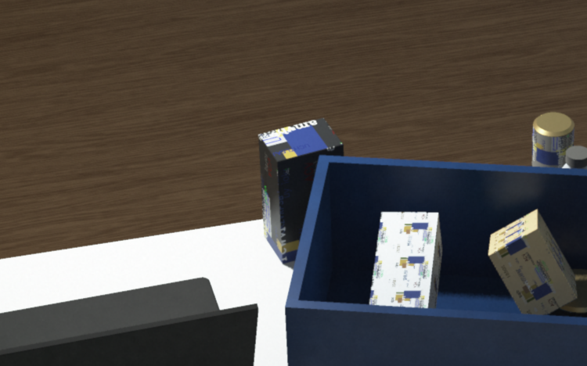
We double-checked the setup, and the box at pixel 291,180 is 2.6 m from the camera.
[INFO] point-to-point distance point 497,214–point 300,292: 0.29 m
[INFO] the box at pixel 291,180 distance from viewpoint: 2.6 m
